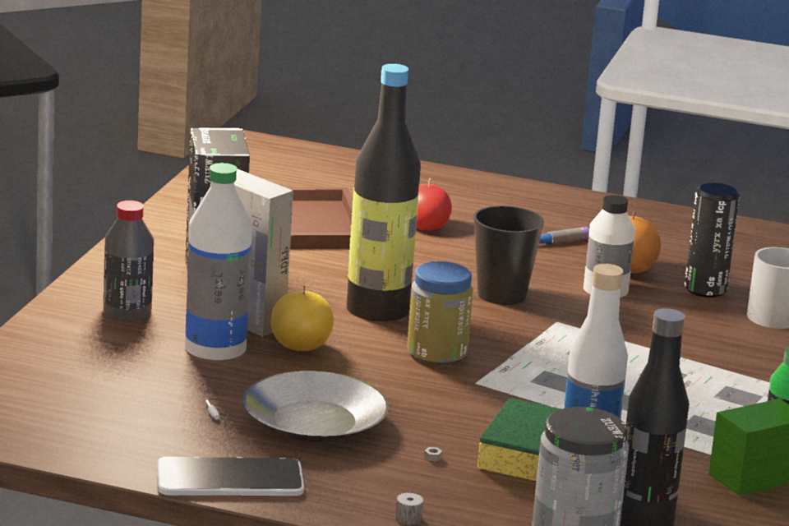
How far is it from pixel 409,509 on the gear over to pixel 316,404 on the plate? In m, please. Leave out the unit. 0.27
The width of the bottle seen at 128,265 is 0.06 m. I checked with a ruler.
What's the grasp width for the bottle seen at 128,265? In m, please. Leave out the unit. 0.06
